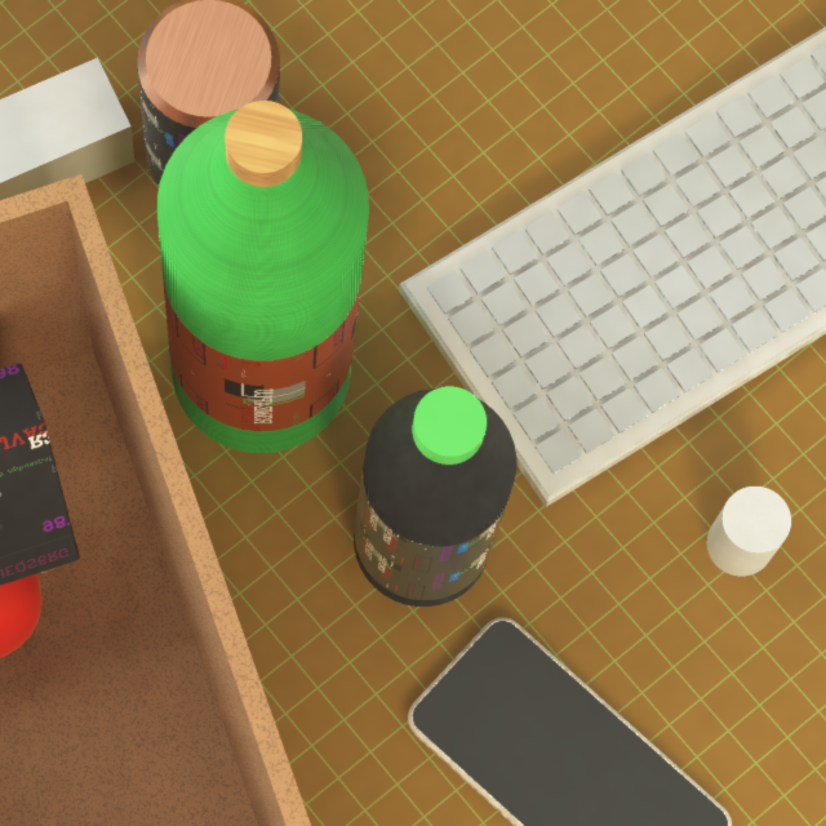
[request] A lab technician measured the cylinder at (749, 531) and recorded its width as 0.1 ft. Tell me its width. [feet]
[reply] 0.1 ft
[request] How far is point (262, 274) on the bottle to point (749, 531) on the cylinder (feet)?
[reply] 1 ft
